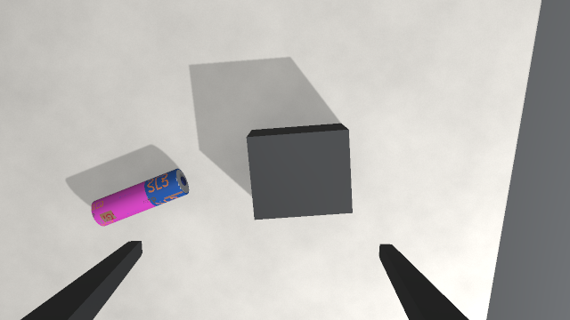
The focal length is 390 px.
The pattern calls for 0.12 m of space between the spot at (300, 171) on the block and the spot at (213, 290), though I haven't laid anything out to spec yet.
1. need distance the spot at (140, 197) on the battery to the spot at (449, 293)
roughly 0.258 m
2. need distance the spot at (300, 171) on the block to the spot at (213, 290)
roughly 0.137 m
